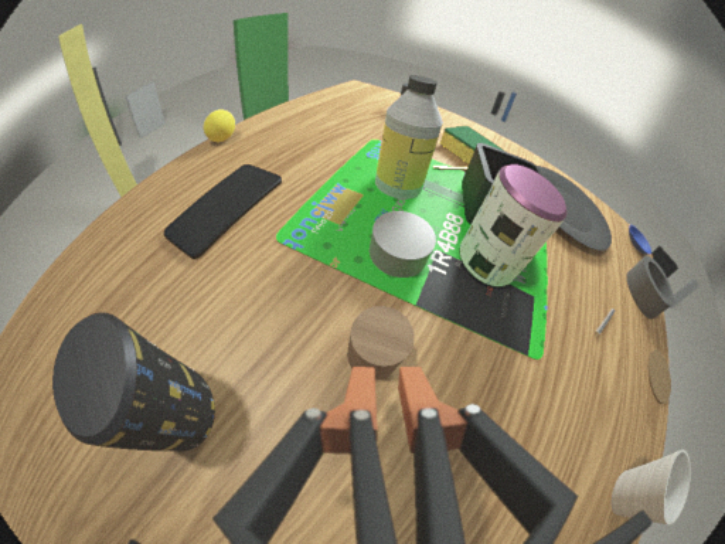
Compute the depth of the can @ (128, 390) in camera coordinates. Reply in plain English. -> Along the camera's viewing axis, the can @ (128, 390) is 8 centimeters out.
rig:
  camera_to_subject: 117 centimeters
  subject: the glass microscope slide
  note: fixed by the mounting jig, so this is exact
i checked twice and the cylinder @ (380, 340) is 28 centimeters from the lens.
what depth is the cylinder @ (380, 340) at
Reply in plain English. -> Seen from the camera, the cylinder @ (380, 340) lies at a depth of 28 centimeters.
